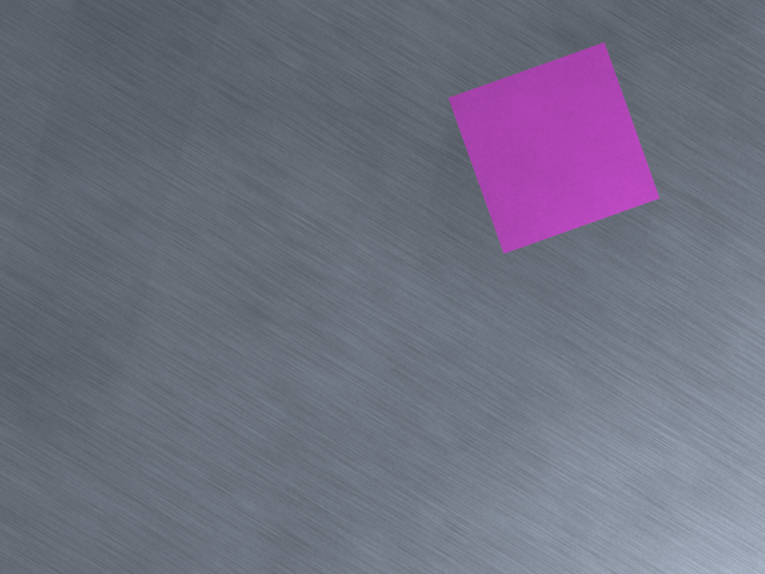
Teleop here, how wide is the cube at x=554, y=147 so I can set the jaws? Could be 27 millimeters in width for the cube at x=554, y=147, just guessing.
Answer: 41 millimeters.
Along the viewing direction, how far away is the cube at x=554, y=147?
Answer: 1038 millimeters.
